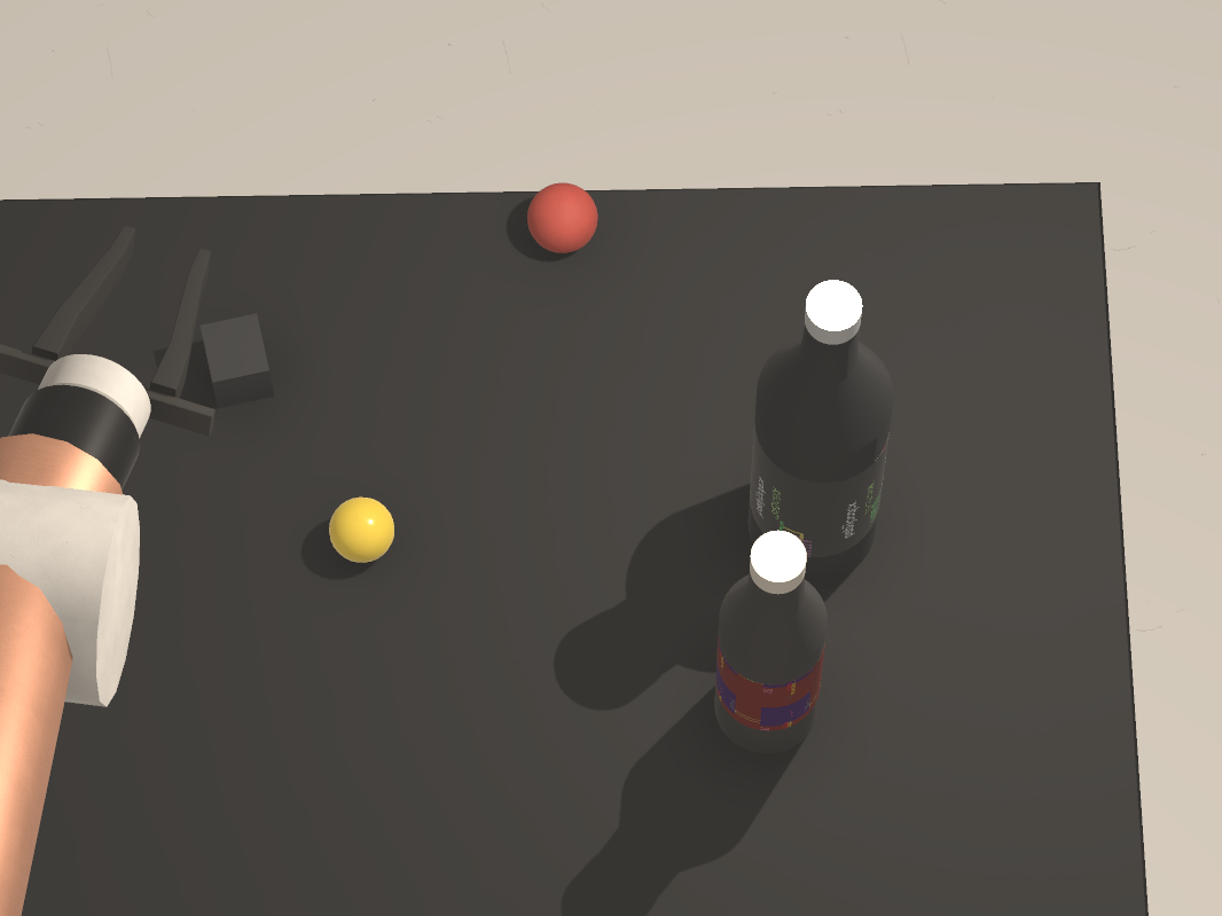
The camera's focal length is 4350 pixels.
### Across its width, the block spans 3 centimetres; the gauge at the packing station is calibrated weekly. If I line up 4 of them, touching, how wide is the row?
12 centimetres

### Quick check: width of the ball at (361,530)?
approx. 3 centimetres

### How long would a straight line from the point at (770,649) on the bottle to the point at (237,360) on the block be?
approx. 35 centimetres

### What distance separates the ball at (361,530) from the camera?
approx. 224 centimetres

